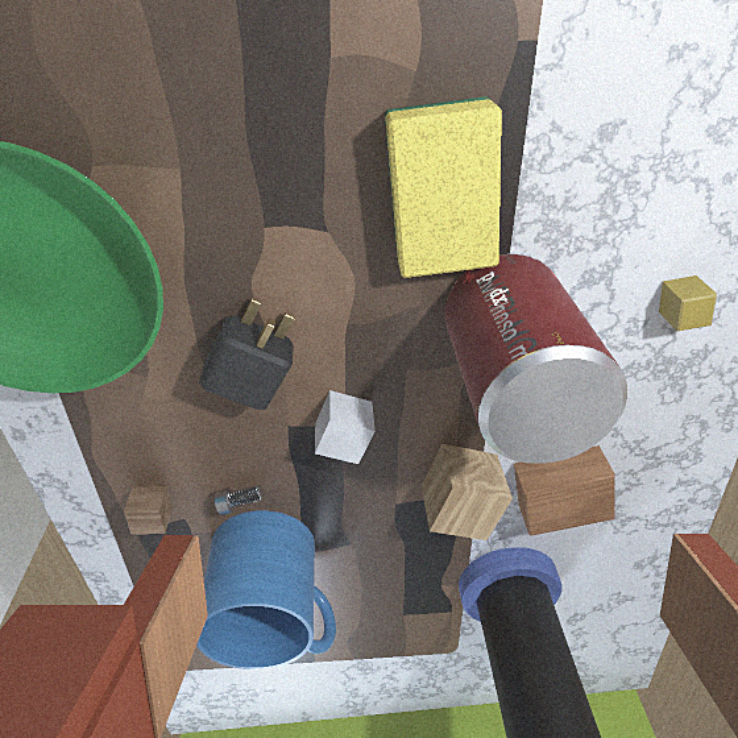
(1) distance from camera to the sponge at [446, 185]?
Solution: 310 mm
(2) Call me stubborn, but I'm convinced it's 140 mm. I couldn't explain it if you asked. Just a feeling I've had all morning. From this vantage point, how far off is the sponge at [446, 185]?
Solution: 310 mm
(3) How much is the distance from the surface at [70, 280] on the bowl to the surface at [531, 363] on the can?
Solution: 265 mm
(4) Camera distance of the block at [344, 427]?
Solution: 394 mm
